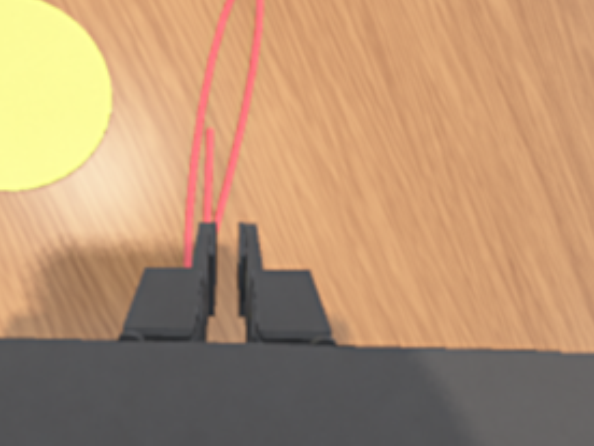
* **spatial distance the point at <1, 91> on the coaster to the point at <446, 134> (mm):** 241
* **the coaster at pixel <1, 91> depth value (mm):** 143
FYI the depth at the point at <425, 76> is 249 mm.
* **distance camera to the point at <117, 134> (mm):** 170
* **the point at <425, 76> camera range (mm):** 249
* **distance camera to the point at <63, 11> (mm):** 157
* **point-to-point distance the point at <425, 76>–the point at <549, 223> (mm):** 129
